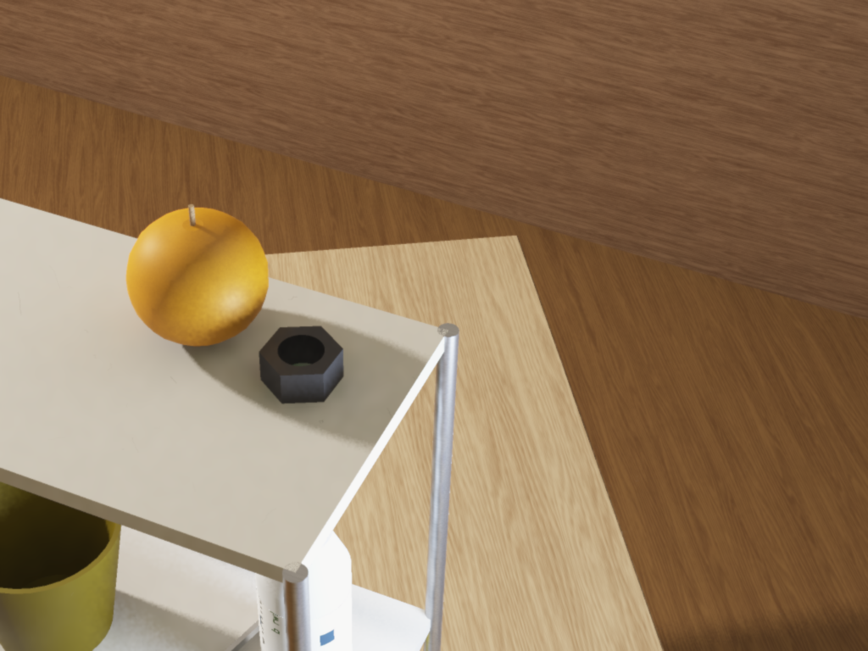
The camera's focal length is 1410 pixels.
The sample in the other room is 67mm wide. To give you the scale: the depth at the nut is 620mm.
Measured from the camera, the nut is 620mm away.
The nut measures 36mm across.
